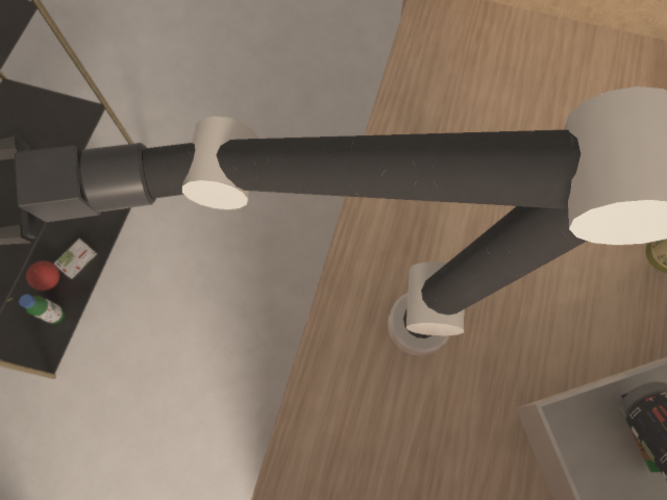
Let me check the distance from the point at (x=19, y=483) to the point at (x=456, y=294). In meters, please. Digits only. 1.287
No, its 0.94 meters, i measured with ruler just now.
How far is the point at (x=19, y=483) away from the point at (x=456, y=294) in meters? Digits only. 0.94
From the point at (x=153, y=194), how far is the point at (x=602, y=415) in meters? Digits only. 0.452
